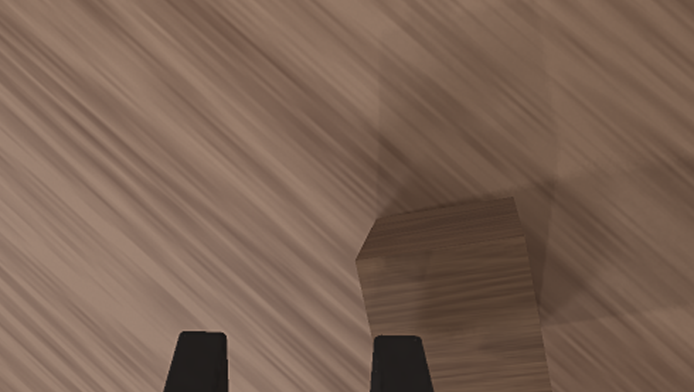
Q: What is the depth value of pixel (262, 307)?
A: Approximately 20.8 cm.
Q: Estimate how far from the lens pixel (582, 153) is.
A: Approximately 18.2 cm.
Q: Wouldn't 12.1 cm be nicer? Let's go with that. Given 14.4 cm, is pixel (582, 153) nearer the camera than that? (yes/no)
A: No.
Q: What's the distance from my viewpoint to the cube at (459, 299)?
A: Approximately 15.6 cm.
